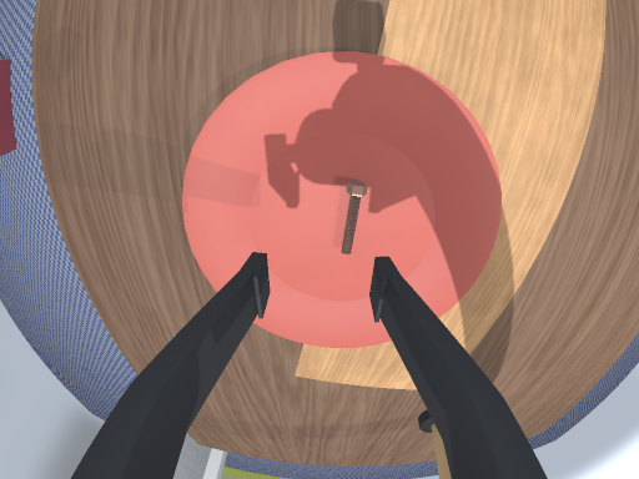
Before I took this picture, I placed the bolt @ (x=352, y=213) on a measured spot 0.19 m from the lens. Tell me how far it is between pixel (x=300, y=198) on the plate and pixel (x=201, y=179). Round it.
approx. 0.08 m
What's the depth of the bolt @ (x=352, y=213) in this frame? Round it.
0.19 m
